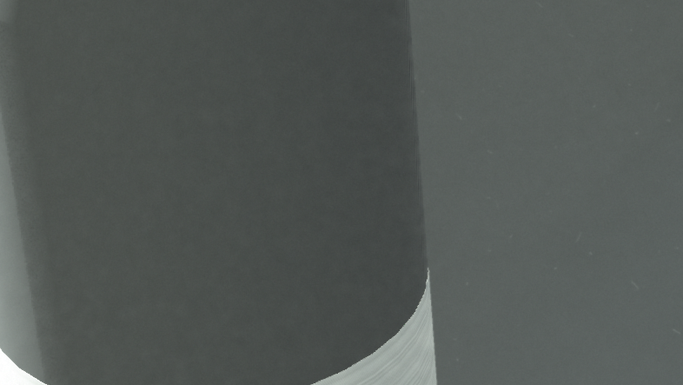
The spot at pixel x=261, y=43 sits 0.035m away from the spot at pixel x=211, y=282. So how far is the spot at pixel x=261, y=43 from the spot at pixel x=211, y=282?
0.035m

